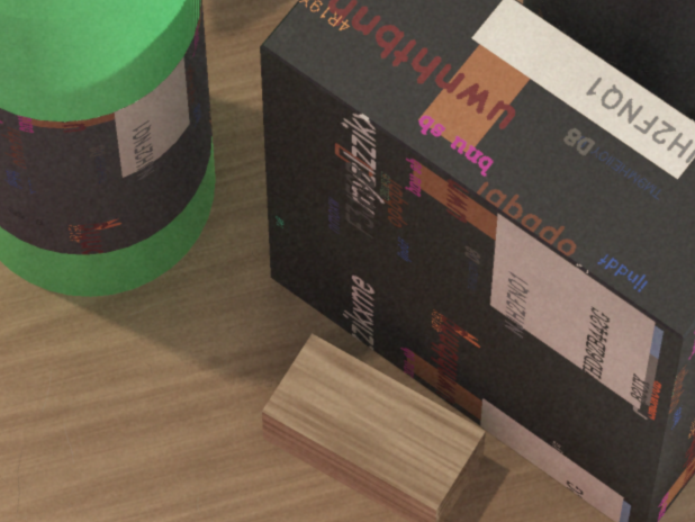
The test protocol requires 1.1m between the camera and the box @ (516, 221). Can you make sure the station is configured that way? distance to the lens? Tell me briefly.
Depth: 1.34m.
